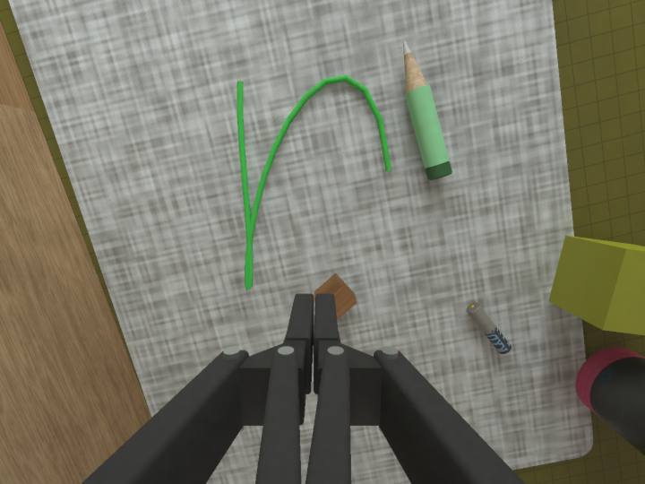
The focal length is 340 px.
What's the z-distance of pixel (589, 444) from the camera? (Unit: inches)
The depth is 11.2 inches.

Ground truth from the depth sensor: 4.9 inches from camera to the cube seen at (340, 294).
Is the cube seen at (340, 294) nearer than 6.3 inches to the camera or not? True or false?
True

